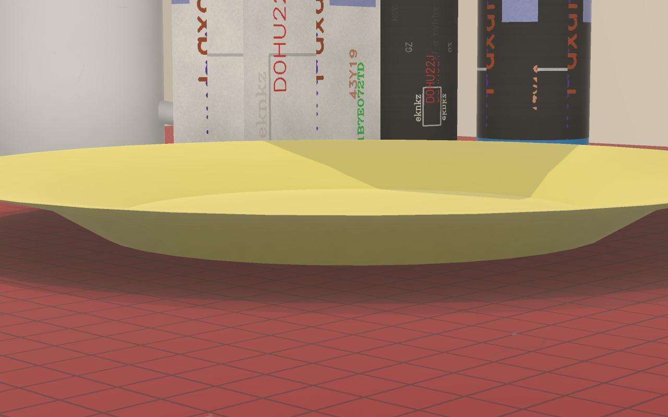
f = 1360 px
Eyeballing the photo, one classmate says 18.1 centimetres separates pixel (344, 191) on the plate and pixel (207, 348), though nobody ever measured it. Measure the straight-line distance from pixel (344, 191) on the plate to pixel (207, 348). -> 21.5 centimetres
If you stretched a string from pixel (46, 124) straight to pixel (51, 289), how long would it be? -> 28.1 centimetres
